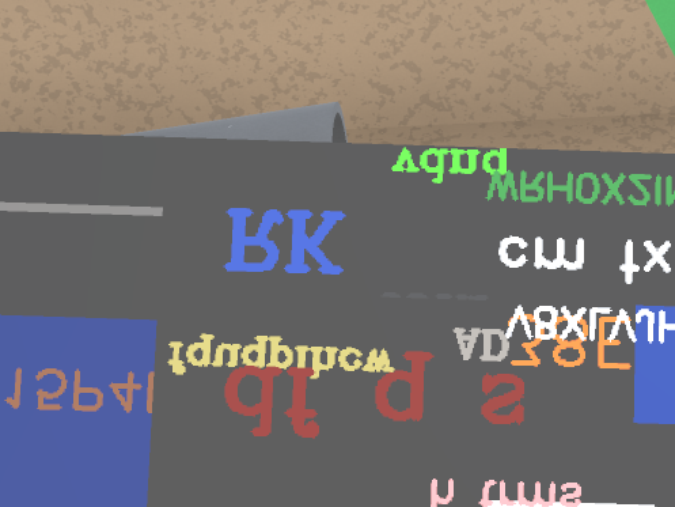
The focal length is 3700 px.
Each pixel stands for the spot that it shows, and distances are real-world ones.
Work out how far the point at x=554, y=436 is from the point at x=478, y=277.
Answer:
Approx. 0.037 m
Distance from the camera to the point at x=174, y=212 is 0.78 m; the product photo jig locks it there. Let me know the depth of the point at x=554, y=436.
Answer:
Approx. 0.766 m
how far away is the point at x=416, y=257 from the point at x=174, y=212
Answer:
Approx. 0.052 m
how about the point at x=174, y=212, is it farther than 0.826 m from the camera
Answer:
No
